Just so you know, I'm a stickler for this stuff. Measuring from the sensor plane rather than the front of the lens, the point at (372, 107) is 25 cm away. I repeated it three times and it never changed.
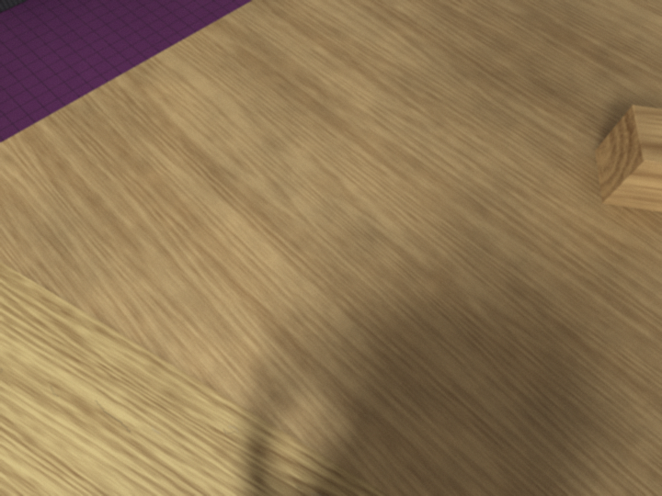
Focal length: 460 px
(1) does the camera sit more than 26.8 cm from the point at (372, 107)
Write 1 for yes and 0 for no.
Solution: 0
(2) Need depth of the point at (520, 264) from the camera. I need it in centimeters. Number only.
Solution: 20.7
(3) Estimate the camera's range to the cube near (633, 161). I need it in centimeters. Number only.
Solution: 20.3
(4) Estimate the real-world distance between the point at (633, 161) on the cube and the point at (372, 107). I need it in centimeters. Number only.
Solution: 12.6
